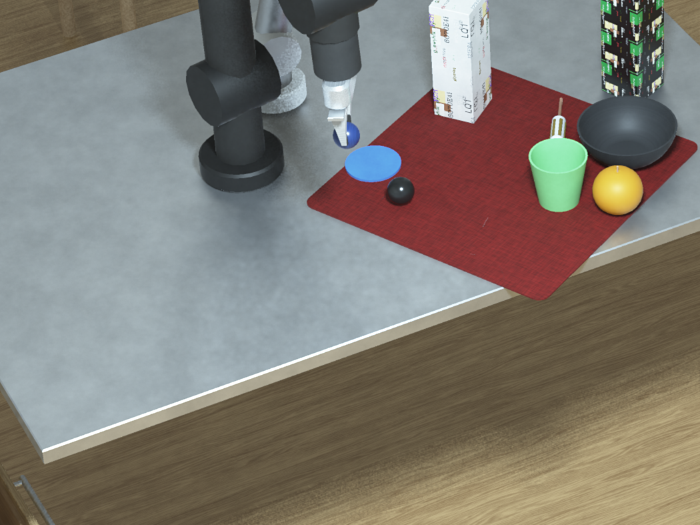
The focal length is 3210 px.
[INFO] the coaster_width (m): 0.09
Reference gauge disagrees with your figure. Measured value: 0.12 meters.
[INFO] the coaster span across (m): 0.12
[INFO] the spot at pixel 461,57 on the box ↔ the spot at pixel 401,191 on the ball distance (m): 0.35
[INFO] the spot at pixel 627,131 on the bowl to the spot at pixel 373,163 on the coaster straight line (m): 0.56
